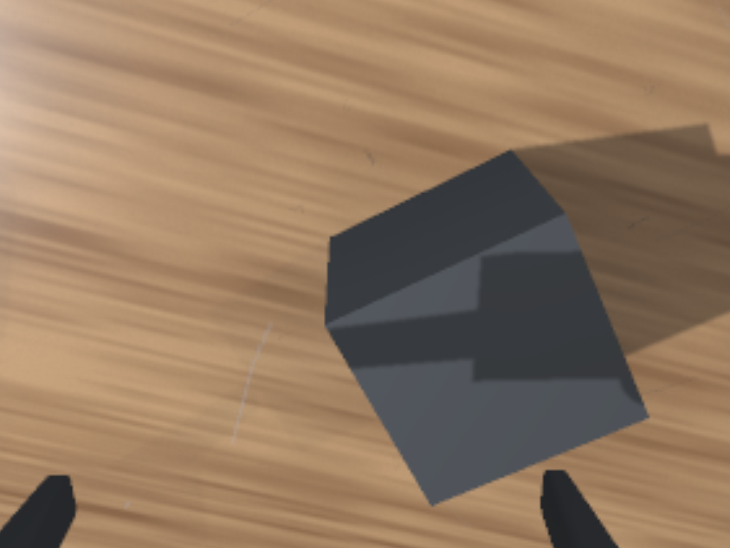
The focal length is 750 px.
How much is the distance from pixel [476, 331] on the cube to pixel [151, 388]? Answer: 3.3 inches
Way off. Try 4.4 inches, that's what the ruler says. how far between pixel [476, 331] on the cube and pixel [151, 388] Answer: 4.4 inches
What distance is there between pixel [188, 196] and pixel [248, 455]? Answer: 3.4 inches
